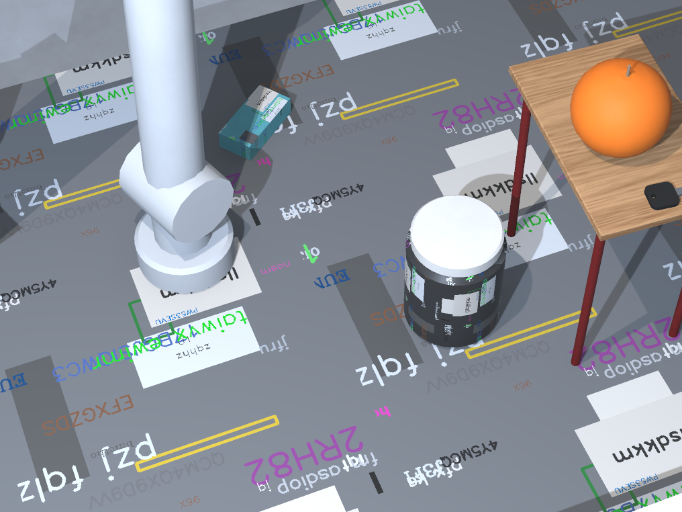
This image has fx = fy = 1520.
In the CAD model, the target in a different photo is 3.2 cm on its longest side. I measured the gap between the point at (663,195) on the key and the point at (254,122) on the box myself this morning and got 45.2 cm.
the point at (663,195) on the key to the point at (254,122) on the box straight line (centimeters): 45.2
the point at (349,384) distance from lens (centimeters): 129.7
